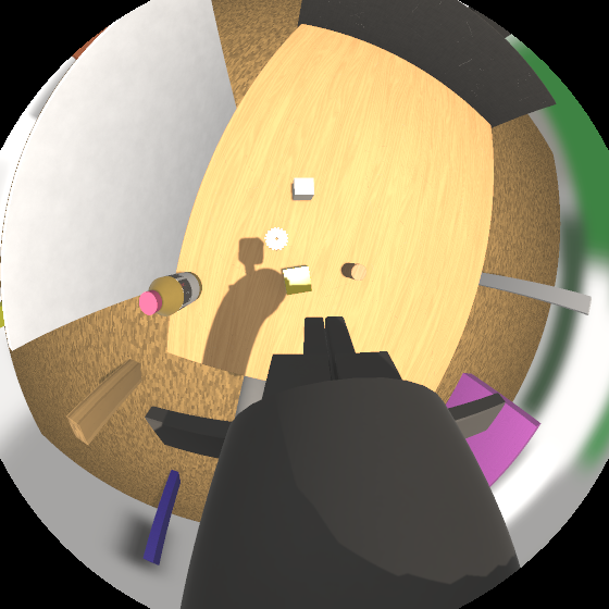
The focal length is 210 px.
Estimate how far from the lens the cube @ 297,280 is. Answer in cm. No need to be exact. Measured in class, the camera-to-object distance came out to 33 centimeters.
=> 33 centimeters.
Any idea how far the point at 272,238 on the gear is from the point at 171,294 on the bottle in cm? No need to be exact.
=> 18 centimeters.
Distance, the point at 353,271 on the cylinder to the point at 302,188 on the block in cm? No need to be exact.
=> 16 centimeters.
